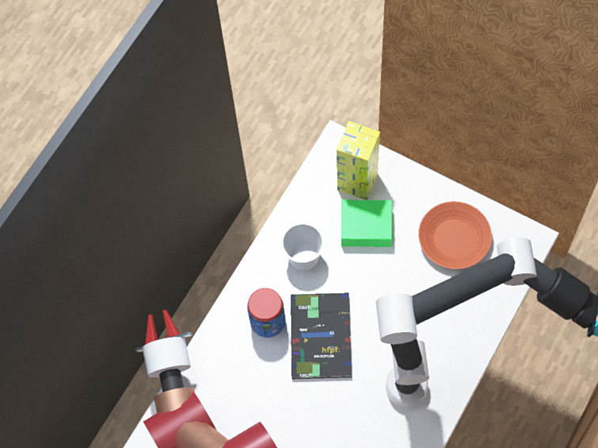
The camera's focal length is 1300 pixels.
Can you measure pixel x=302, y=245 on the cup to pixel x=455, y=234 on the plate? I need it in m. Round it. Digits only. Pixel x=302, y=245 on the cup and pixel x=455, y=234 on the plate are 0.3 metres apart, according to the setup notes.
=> 0.3
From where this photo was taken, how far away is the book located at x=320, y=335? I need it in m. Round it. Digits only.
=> 2.5
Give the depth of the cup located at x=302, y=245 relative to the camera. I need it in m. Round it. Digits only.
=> 2.5
